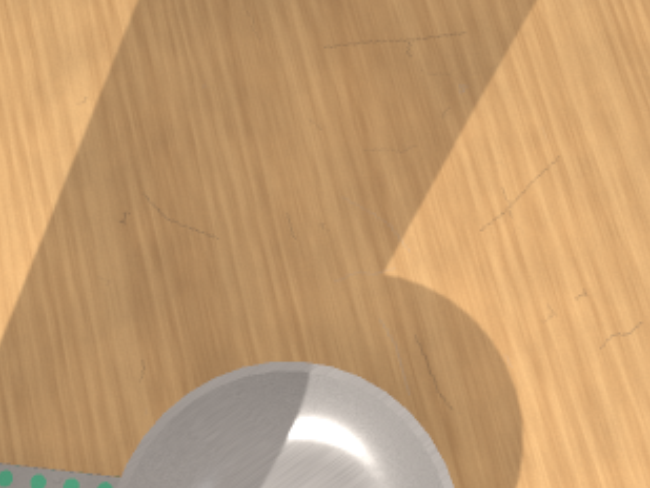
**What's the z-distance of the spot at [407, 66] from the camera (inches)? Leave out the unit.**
10

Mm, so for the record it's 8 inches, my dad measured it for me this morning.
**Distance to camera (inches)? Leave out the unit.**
8

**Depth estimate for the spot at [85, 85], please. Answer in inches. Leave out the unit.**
8.9

